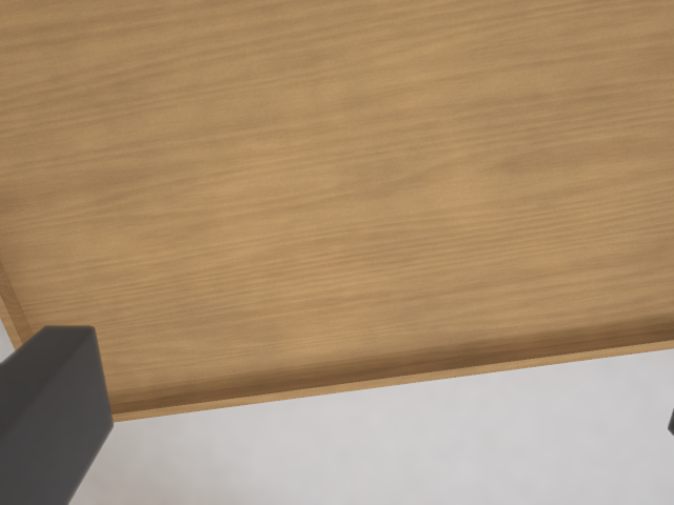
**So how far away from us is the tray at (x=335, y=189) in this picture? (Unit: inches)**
about 7.6 inches

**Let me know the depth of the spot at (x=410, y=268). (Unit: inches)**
about 8 inches

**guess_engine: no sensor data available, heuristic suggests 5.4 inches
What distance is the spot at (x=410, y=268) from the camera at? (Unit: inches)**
about 8 inches

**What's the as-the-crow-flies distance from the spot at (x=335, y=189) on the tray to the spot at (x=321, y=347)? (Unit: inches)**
about 2.7 inches

